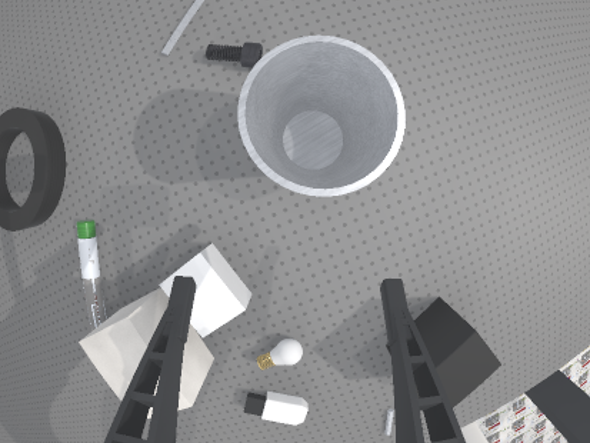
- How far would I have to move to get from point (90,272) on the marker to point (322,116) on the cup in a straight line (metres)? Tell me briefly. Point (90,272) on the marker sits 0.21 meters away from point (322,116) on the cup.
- 0.21 meters, as you mentioned.
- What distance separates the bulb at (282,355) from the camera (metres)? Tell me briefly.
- 0.211 meters.
